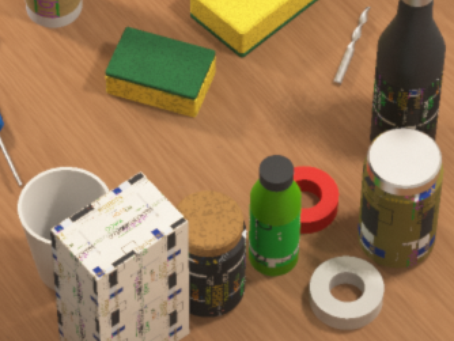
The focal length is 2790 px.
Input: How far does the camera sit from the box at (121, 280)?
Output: approx. 2.32 m
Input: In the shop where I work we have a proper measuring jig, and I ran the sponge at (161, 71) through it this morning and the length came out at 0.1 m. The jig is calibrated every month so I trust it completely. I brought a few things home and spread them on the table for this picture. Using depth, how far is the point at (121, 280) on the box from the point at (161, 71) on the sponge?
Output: approx. 0.35 m
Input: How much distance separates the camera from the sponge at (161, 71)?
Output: approx. 2.71 m
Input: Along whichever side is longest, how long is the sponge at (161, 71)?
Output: 0.1 m
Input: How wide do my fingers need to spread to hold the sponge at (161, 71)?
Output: approx. 0.07 m
